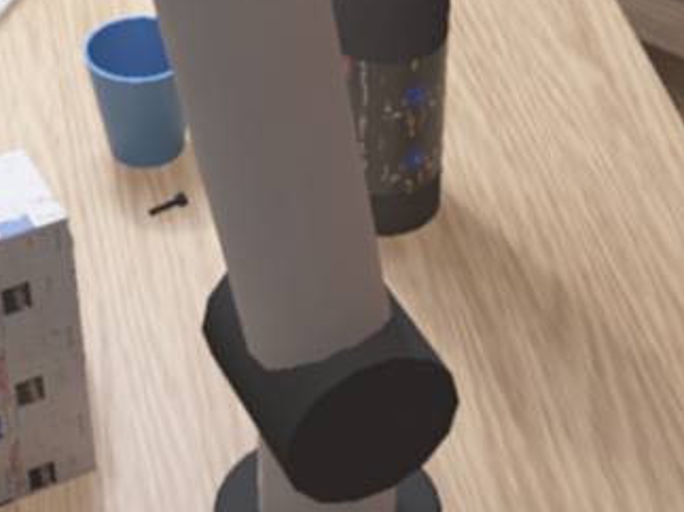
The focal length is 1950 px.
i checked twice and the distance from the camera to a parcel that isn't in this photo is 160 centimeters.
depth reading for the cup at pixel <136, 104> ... 143.1 centimeters.
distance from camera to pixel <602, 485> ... 124.5 centimeters.
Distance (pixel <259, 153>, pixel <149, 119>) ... 52.7 centimeters.
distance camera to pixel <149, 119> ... 144.4 centimeters.
